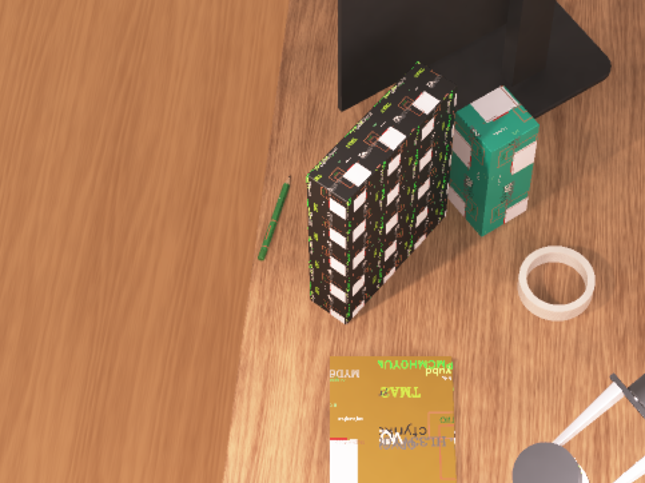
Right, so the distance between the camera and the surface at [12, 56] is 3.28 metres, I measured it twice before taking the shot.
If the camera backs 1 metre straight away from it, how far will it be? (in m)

4.28 metres

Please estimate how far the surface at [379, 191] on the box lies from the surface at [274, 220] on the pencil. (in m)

0.25 metres

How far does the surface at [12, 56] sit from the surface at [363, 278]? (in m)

1.37 metres

